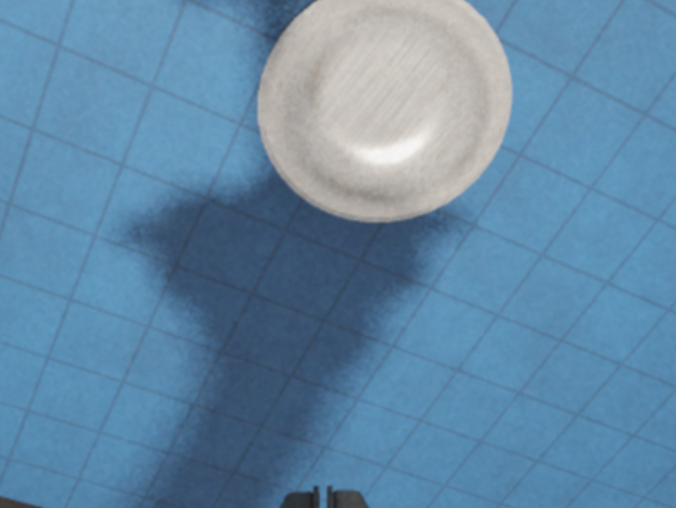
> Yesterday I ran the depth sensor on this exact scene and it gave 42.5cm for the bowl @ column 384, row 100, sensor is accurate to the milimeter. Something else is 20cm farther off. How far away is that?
That comes to 62.5cm.
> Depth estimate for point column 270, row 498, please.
The depth is 58.9cm.
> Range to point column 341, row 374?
The depth is 52.9cm.
